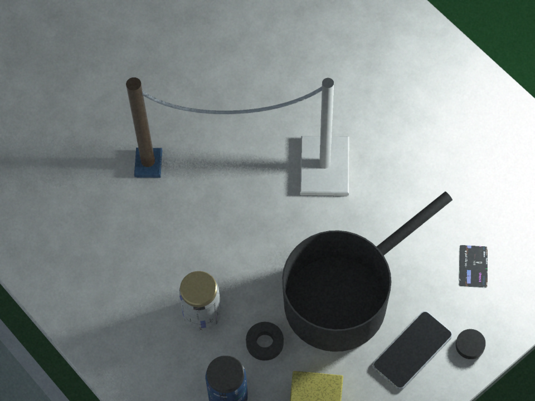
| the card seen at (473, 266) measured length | 0.08 m |
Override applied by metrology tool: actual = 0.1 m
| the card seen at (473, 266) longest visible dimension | 0.1 m |
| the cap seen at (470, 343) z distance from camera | 3.41 m |
